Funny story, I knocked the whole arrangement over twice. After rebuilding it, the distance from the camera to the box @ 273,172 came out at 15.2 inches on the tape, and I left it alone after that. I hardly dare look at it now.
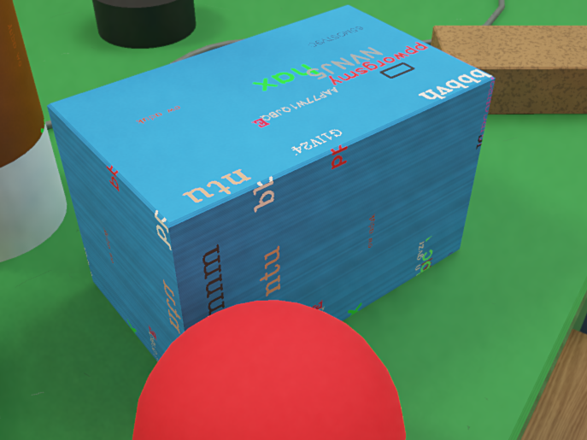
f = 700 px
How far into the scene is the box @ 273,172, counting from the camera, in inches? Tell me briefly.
Seen from the camera, the box @ 273,172 lies at a depth of 15.2 inches.
